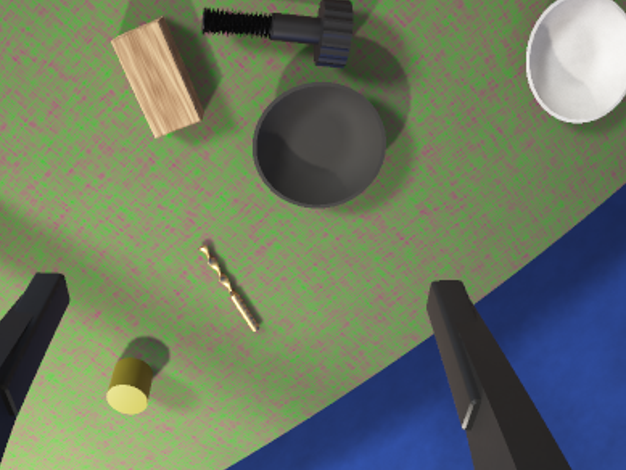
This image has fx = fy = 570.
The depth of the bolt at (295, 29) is 0.363m.
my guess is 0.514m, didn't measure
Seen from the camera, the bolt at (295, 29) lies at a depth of 0.363m.
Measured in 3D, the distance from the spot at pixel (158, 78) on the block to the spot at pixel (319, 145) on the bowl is 0.132m.
